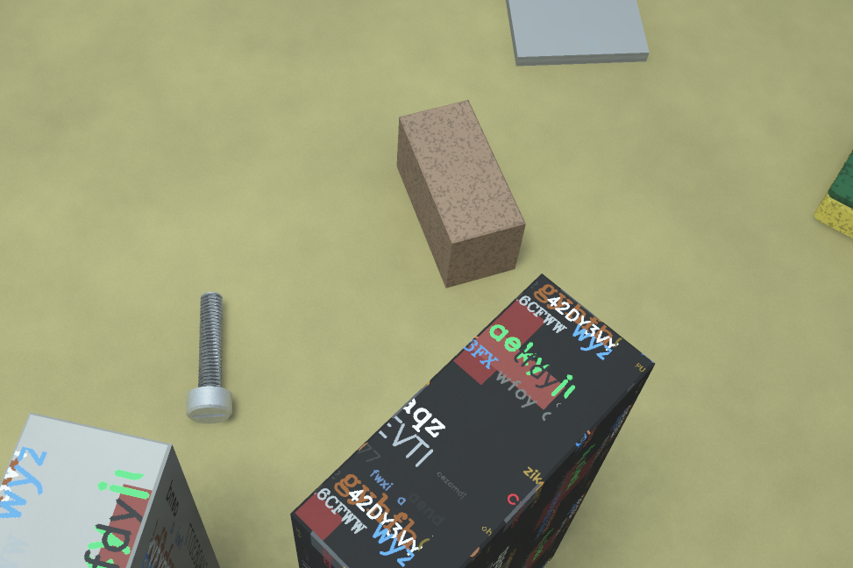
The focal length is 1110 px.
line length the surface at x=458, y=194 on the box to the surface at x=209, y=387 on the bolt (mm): 135
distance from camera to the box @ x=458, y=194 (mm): 482
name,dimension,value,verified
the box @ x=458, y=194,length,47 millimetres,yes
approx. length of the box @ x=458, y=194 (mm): 47
